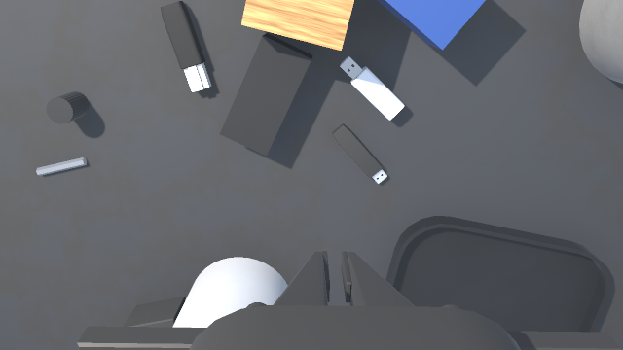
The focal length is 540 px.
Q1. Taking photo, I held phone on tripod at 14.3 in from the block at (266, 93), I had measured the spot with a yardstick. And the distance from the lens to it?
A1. According to the information above, 14.3 in.

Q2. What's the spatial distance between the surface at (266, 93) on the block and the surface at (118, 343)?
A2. Straight line: 10.6 in.

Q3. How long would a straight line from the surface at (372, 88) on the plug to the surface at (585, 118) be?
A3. It comes to 6.3 in.

